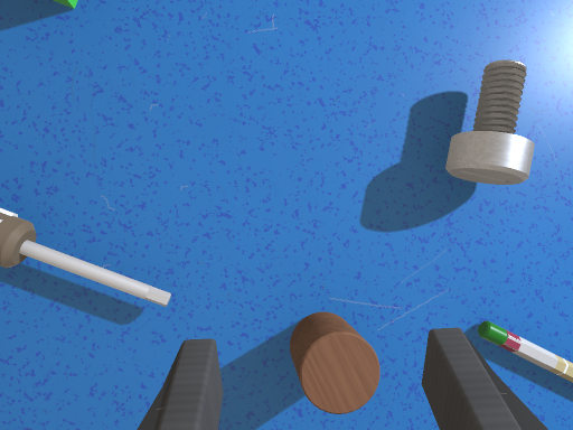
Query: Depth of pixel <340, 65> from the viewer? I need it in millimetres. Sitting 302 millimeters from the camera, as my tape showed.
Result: 302
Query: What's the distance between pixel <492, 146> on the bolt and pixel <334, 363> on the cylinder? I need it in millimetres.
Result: 166
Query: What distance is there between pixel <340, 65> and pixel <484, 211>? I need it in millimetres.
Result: 152
